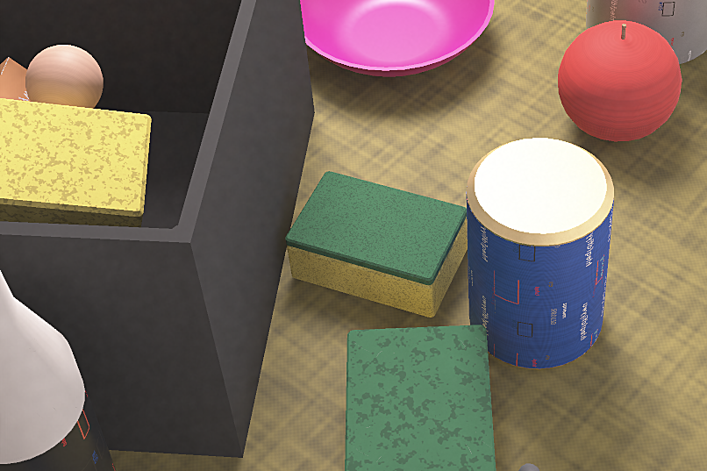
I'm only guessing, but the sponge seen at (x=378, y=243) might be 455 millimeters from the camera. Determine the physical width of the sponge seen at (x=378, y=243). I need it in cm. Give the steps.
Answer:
Distance: about 78.8 cm
Endpoints: (361, 296), (392, 188)
Span in pixels = sqrt((392 - 361)^2 + (296 - 188)^2) = 112 px
Focal length: about 1380 px
Physical span = distance * span in pixels / focal length = 78.8 * 112 / 1380 = 6.4 cm
